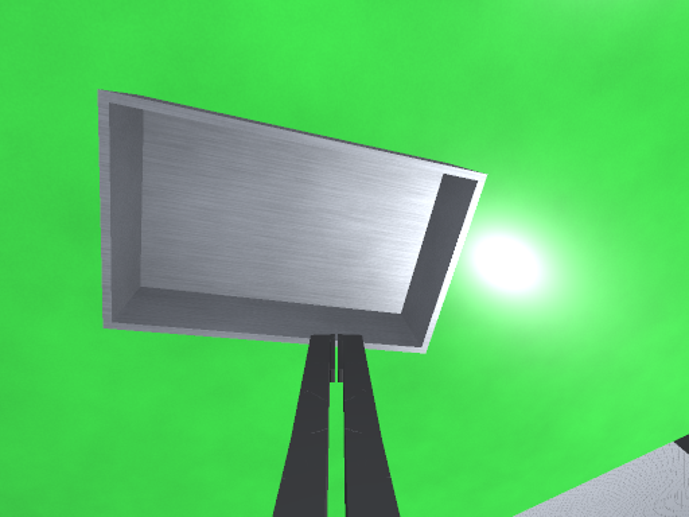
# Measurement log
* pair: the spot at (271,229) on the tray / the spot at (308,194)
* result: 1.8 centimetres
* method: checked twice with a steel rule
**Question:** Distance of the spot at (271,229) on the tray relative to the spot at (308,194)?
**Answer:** It's 1.8 centimetres.

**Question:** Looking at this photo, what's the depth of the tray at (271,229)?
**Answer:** The camera is 12.4 centimetres from the tray at (271,229).

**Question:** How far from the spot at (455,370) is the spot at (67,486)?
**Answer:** 17.9 centimetres

